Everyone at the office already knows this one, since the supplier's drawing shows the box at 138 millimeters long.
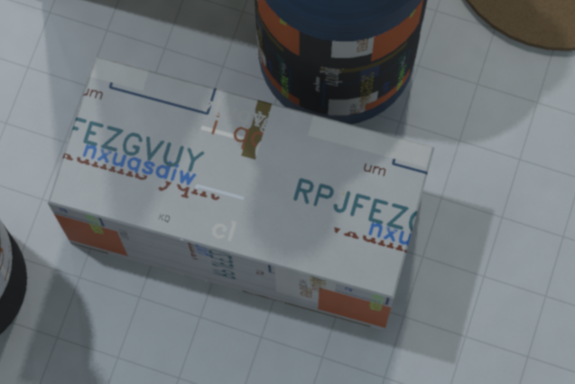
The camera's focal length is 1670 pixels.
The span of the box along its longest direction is 138 millimeters.
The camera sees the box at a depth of 647 millimeters.
